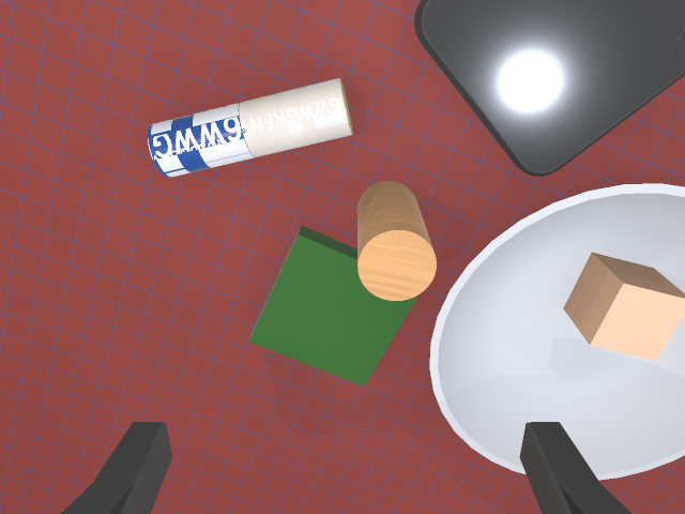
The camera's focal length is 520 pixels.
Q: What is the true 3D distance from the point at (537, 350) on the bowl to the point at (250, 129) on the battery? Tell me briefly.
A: roughly 5.6 inches
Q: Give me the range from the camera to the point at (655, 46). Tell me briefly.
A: I'd say 6.3 inches.
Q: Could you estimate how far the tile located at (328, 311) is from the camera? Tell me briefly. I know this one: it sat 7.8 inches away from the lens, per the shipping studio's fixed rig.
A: It's 7.8 inches away.
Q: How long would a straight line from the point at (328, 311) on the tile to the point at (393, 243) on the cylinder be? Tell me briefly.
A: It comes to 2.5 inches.
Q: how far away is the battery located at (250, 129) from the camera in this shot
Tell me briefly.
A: That's 6.4 inches.
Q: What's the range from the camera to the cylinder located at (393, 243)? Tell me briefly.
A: It's 5.7 inches away.
